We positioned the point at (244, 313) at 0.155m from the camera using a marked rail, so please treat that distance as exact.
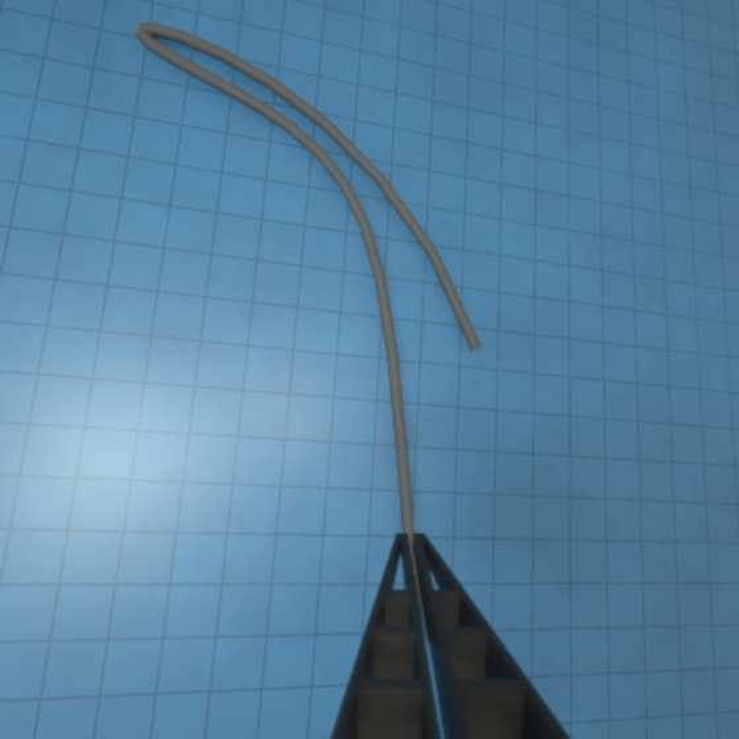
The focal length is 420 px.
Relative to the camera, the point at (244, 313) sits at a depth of 0.155m.
